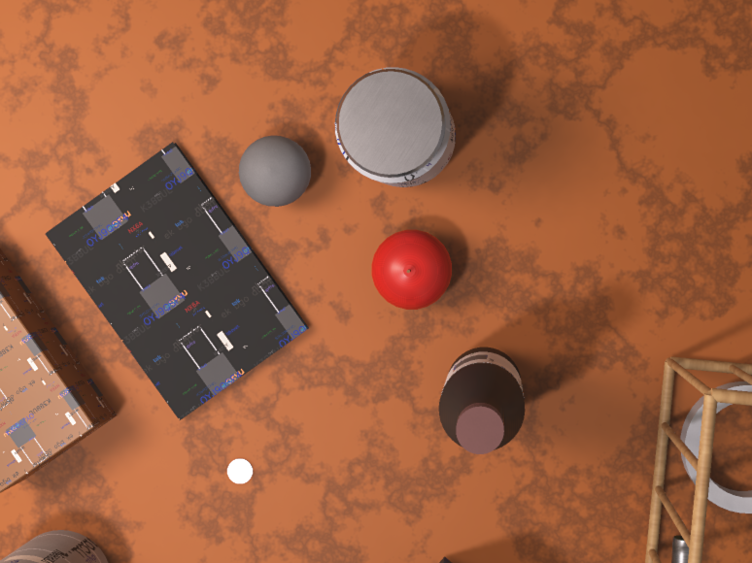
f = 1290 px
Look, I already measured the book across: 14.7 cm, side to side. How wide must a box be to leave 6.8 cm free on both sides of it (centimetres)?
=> 28.3 cm
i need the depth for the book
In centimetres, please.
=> Approximately 119.4 cm
